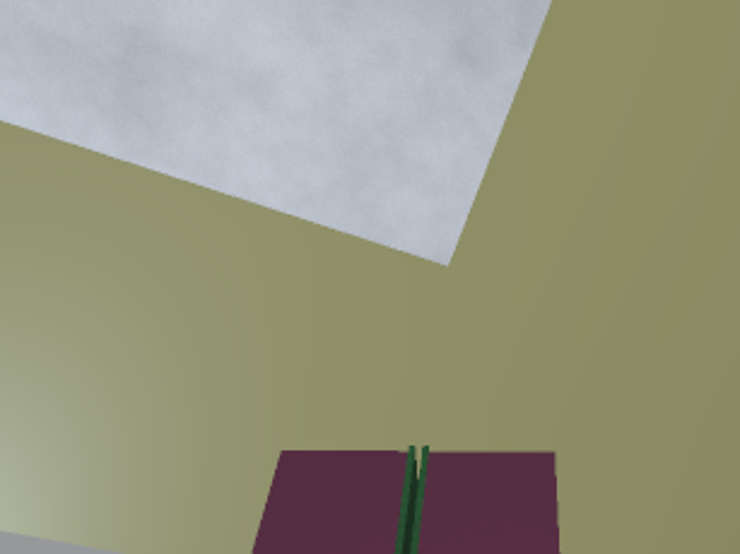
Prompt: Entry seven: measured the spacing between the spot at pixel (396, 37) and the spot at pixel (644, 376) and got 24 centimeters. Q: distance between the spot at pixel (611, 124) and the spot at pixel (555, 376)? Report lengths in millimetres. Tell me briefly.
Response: I get 160 mm.

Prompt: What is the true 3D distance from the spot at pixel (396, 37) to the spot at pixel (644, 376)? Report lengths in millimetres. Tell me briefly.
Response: The answer is 240 mm.

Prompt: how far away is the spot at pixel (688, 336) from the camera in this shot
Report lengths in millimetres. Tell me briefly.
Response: It's 518 mm away.

